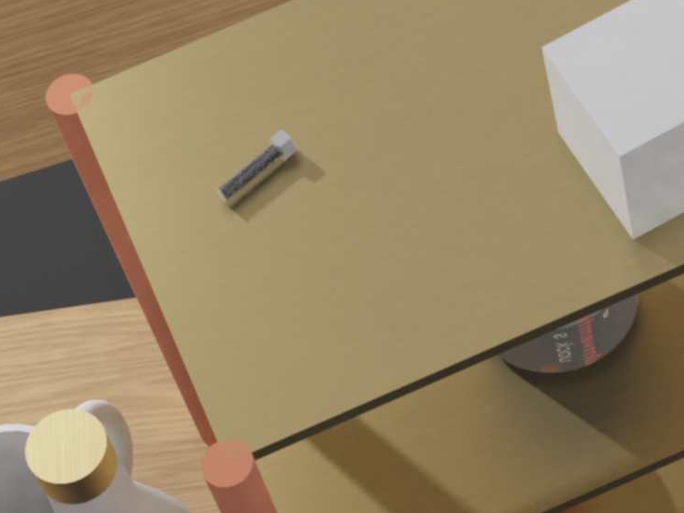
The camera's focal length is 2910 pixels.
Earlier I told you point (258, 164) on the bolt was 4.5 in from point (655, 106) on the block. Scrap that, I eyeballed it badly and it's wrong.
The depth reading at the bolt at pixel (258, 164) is 41.2 in.
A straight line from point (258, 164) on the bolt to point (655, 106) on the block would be 6.1 in long.
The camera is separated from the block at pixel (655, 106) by 38.3 in.
